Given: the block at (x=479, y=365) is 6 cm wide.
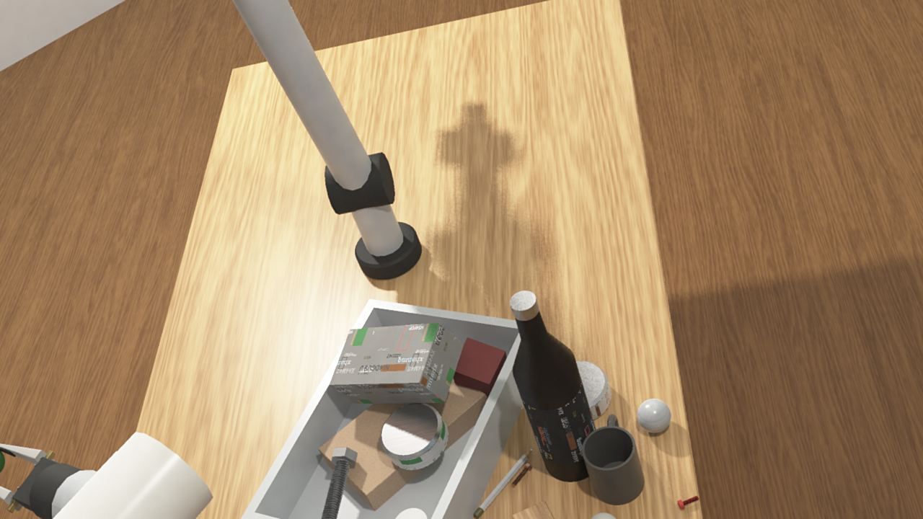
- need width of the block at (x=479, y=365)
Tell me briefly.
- 6 cm wide.
